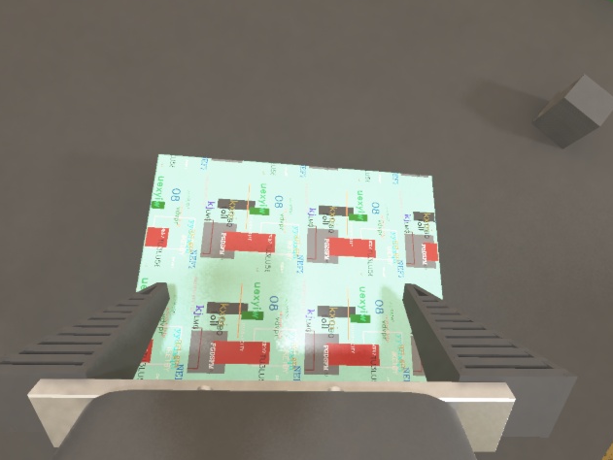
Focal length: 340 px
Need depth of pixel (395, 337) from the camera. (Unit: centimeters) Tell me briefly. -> 18 centimetres or so.
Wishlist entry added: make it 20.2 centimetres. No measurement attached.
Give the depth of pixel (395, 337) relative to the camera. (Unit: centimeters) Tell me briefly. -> 18 centimetres or so.
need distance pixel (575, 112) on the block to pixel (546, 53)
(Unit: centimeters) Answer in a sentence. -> I get 8.7 centimetres.
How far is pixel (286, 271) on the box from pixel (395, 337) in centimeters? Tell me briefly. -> roughly 6.7 centimetres
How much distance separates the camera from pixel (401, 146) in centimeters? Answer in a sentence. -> It's about 25.1 centimetres away.
